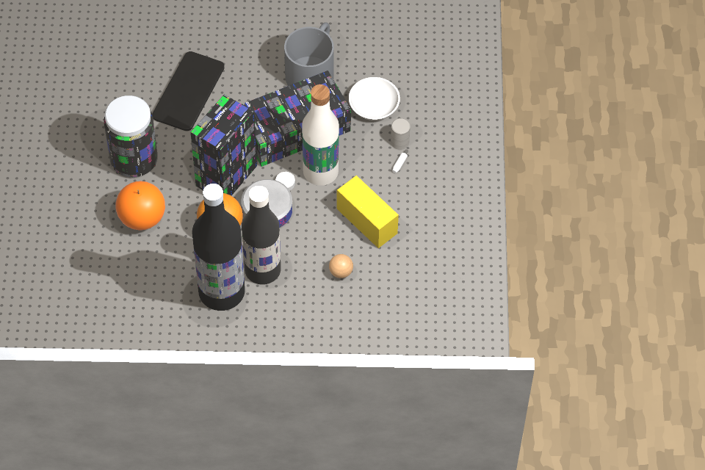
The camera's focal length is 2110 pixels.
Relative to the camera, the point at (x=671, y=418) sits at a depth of 4.29 m.
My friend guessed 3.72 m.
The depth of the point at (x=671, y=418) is 4.29 m.
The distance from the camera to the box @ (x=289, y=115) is 3.54 m.
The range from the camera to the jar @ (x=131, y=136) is 3.44 m.
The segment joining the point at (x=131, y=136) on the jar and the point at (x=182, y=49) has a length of 0.3 m.
